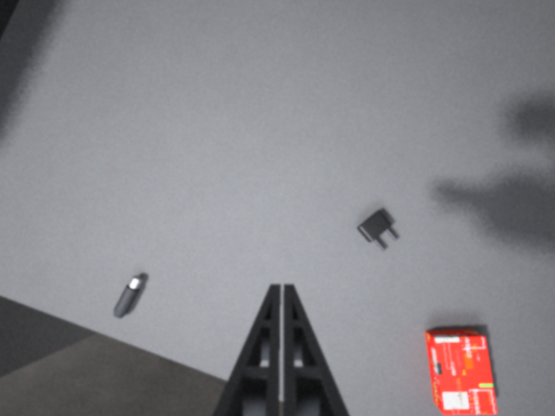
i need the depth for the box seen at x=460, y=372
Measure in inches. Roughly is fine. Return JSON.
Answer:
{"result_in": 13}
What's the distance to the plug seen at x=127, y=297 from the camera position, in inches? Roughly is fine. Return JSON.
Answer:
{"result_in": 15}
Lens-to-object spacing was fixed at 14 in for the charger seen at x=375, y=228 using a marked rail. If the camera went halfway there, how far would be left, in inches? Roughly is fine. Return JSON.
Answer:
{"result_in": 7}
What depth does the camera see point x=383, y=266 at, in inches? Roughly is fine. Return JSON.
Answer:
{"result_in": 14}
